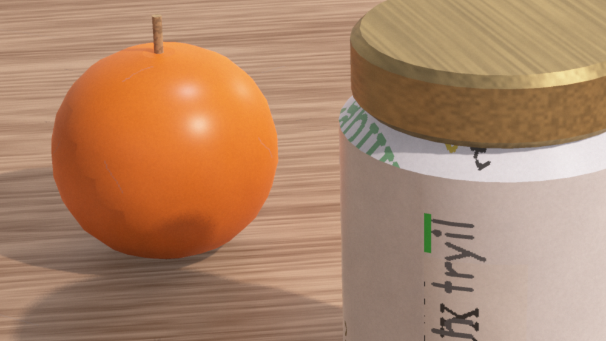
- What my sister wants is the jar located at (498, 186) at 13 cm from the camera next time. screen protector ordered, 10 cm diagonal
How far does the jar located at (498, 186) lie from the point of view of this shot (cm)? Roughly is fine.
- roughly 36 cm
